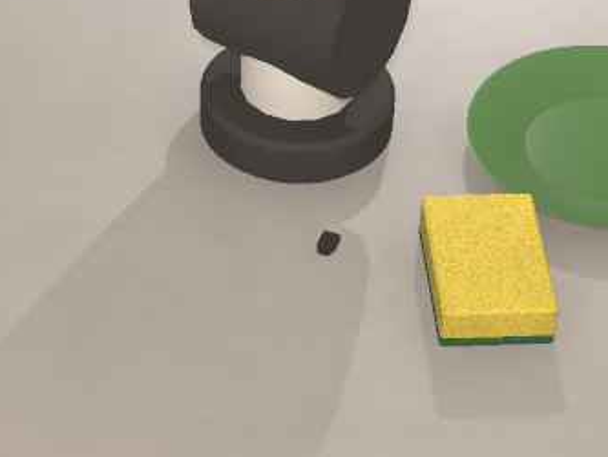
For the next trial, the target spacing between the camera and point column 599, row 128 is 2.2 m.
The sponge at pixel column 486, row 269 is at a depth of 1.4 m.
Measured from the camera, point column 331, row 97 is 1.5 m away.
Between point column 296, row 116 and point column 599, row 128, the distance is 0.2 m.
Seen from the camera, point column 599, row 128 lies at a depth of 1.6 m.
